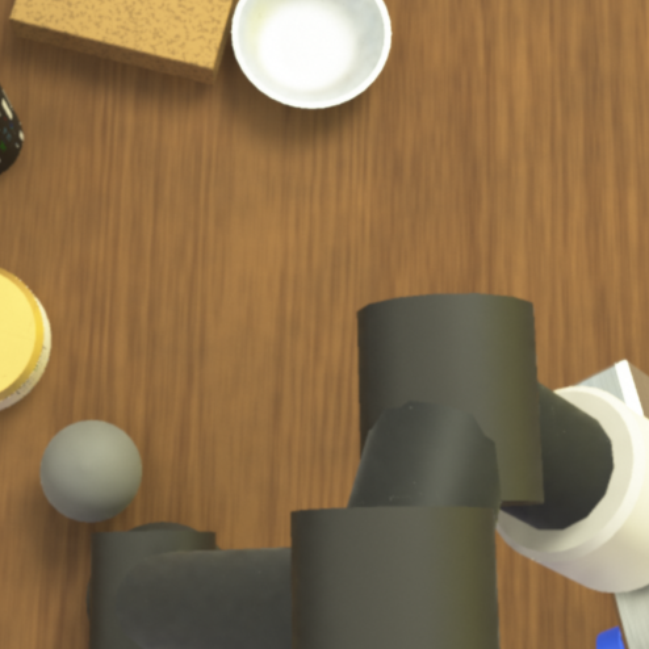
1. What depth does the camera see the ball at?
28 inches.
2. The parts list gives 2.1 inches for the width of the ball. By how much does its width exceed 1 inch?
1.1 inches.
